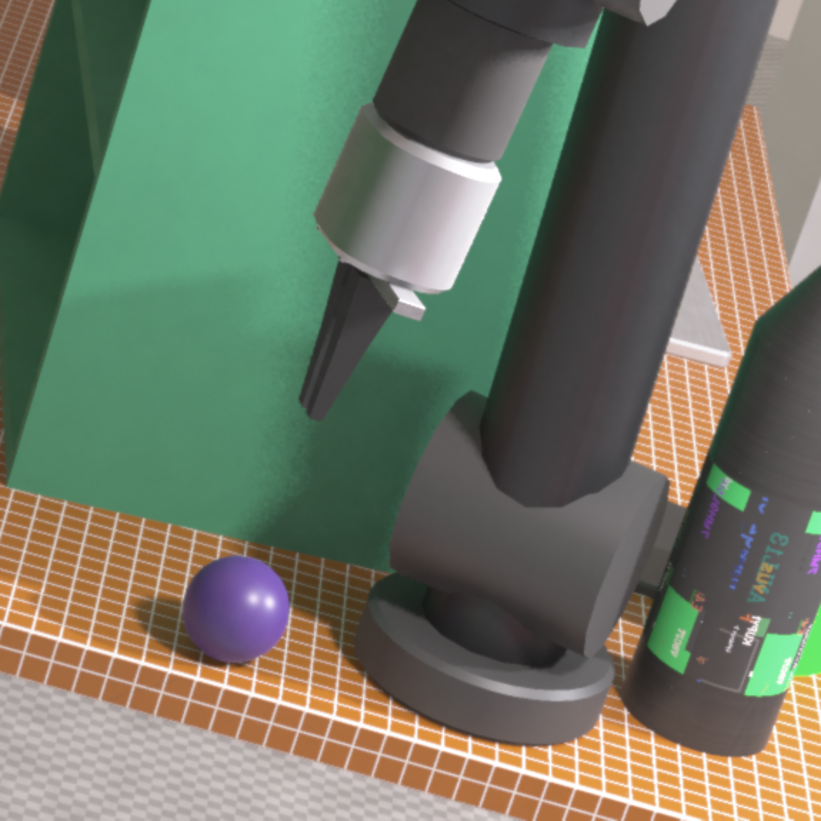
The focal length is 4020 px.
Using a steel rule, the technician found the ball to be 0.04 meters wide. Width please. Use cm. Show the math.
True size ~ 4.0 cm (your figure)
So the width is 4.0 cm.
